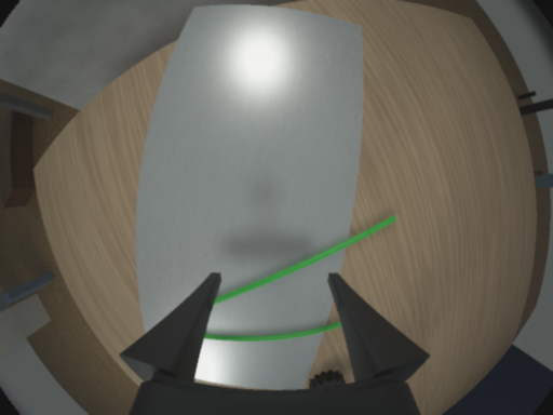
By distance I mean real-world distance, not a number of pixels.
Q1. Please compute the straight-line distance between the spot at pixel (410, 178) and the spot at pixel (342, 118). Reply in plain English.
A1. The spot at pixel (410, 178) and the spot at pixel (342, 118) are 9.9 cm apart.

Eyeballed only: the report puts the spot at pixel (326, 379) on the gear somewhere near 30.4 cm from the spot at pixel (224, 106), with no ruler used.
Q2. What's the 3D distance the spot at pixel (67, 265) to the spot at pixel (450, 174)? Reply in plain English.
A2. Going straight from the spot at pixel (67, 265) to the spot at pixel (450, 174) covers 53.5 cm.

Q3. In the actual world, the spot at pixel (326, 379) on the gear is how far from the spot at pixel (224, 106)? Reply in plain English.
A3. The distance from the spot at pixel (326, 379) on the gear to the spot at pixel (224, 106) is 33.1 cm.

